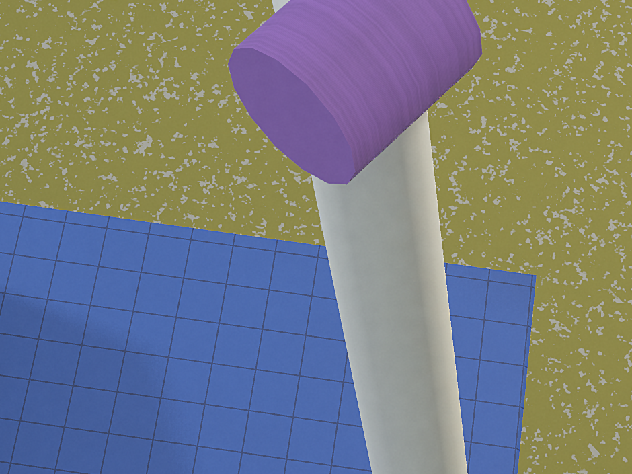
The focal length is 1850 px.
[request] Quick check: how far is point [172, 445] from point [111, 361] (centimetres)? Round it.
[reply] 7
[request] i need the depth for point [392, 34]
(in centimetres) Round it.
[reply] 57
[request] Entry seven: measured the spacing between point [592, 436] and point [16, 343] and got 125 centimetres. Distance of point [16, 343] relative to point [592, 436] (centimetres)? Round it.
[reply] 125
